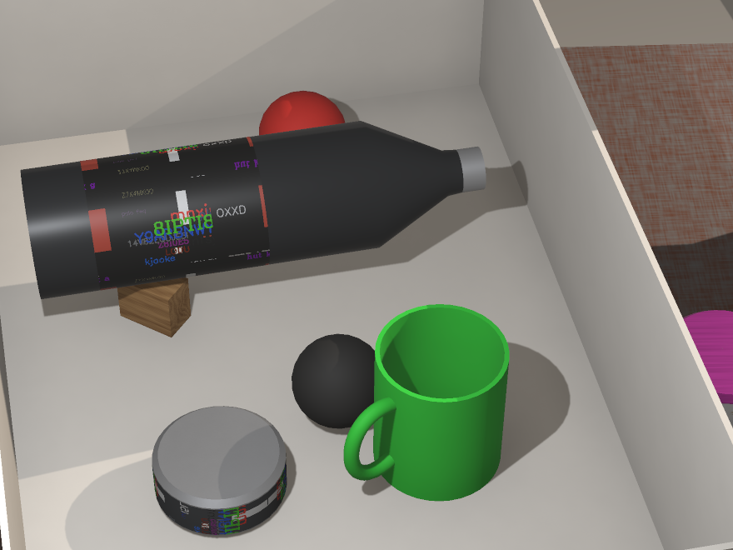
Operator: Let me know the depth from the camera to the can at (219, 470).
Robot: 121.8 centimetres.
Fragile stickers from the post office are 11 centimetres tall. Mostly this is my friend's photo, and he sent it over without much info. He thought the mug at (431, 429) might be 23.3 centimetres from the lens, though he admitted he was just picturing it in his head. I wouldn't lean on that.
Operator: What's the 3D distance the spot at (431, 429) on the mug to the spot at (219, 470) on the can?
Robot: 13.7 centimetres.
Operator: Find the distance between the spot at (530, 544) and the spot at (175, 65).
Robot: 48.1 centimetres.
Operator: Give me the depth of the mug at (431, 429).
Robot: 119.9 centimetres.
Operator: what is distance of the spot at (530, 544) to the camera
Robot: 122.3 centimetres.
